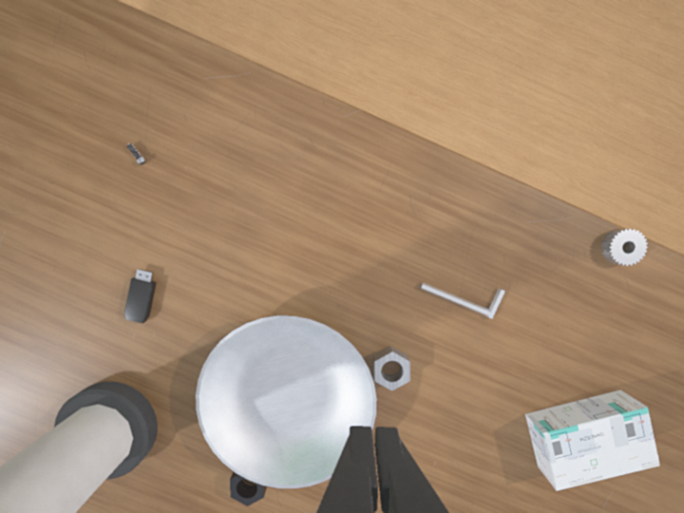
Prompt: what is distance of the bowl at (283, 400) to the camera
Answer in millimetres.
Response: 355 mm

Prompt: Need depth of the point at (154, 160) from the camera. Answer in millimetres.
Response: 337 mm

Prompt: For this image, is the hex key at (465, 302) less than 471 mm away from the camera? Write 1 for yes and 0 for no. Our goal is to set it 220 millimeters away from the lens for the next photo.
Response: 1

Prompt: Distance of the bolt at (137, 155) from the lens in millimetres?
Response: 331 mm

